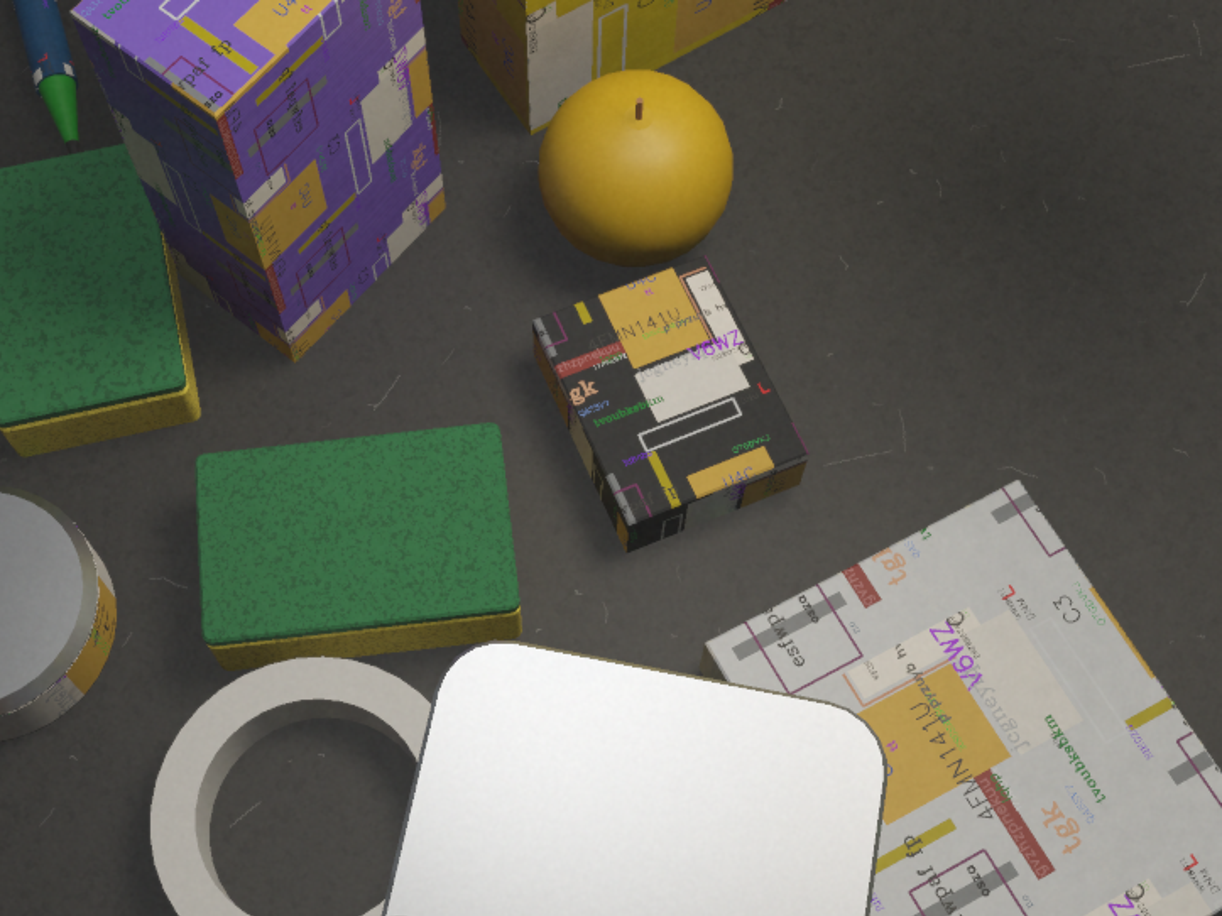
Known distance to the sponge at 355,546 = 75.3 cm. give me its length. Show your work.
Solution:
Depth = 75.3 cm (as stated)
Endpoints: (200, 564), (511, 529)
Size in pixels = √((511 − 200)² + (564 − 529)²) = 313 px
Focal length ≈ 1730 px
True size = depth × size in pixels ÷ focal length = 75.3 × 313 ÷ 1730 = 13.6 cm
